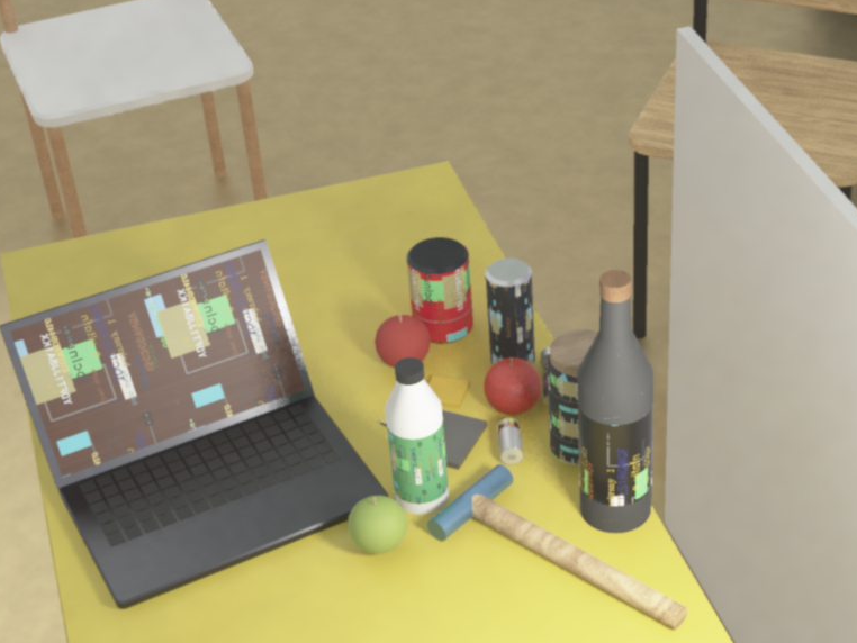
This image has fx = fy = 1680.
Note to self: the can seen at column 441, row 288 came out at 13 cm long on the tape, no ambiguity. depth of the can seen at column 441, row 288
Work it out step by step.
Real size ~ 13.0 cm (your figure)
Endpoints: (435, 237), (445, 343)
Size in pixels = sqrt((445 - 435)**2 + (343 - 237)**2) = 106 px
Depth = focal length * real size / size in pixels = 1680 * 13.0 / 106 = 206.0 cm
